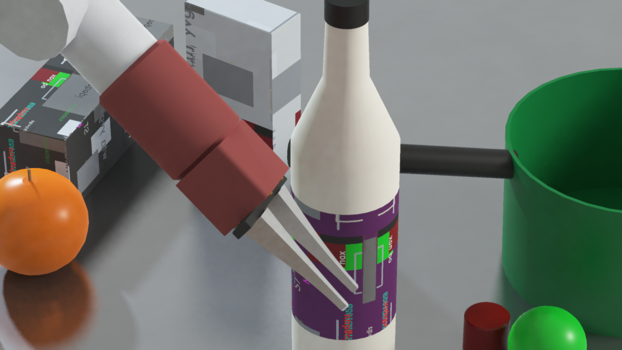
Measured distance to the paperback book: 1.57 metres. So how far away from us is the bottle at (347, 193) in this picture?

1.49 metres, roughly.

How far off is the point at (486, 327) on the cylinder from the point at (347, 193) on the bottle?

Straight line: 0.17 metres.

